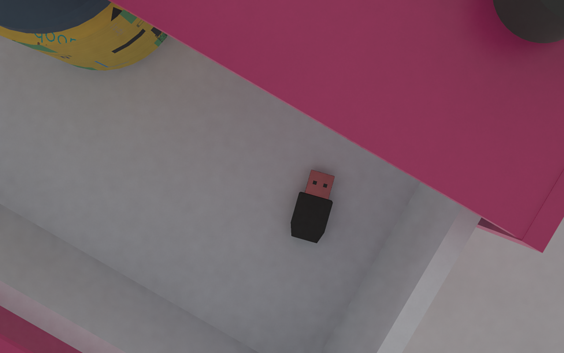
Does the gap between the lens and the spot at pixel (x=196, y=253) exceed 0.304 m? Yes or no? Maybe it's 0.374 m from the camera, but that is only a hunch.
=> yes
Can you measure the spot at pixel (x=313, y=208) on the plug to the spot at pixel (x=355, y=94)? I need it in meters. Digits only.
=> 0.138
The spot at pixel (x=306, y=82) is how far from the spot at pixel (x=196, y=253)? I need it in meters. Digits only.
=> 0.164
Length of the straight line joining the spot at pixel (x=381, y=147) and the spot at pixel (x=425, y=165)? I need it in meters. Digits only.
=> 0.015
